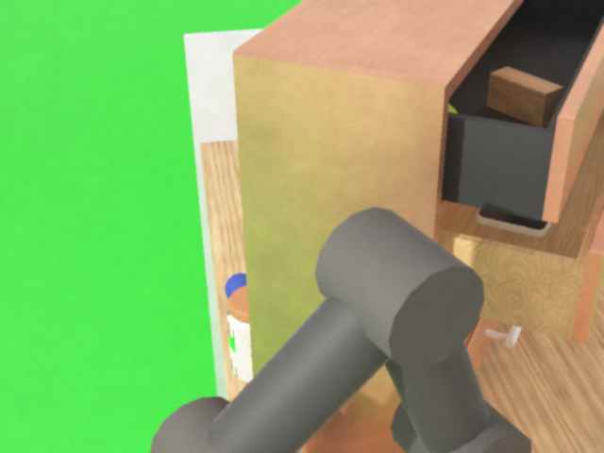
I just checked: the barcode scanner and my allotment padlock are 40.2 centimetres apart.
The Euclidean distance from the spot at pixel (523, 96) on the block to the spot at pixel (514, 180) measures 17.1 centimetres.
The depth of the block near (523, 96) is 83 centimetres.
